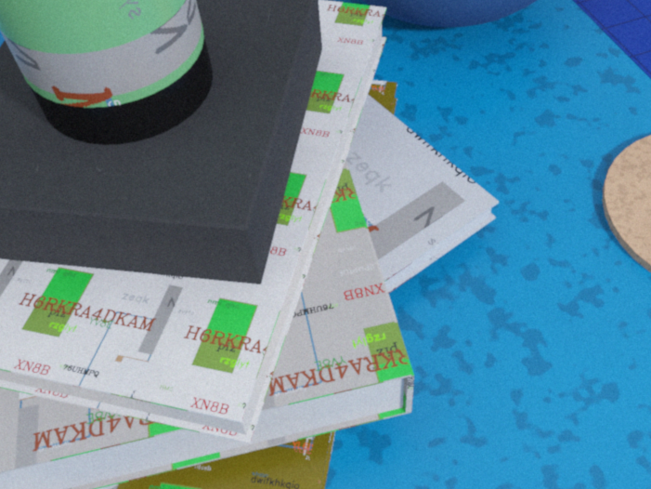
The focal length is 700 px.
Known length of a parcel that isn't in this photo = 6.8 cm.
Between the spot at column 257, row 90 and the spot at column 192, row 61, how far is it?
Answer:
2.3 cm
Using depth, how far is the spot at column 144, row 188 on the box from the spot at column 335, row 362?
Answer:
7.6 cm
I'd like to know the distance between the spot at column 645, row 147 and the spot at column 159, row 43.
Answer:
23.3 cm
